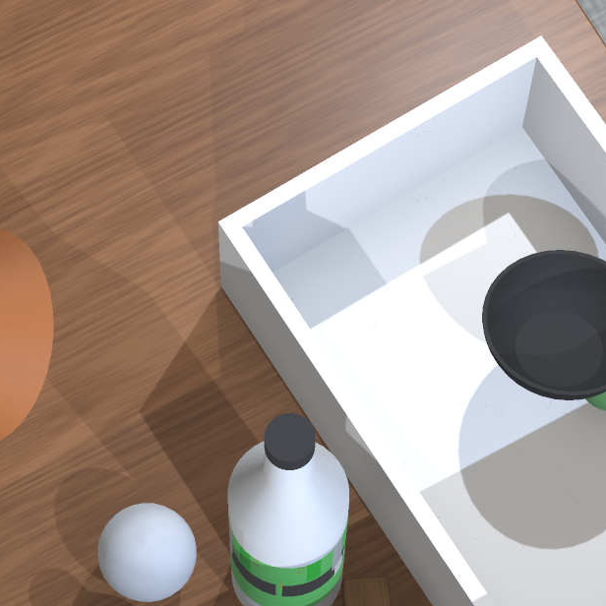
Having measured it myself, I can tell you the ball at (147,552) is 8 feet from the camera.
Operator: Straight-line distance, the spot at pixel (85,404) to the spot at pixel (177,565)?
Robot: Straight line: 0.7 feet.
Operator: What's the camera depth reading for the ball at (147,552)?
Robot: The camera is 8 feet from the ball at (147,552).
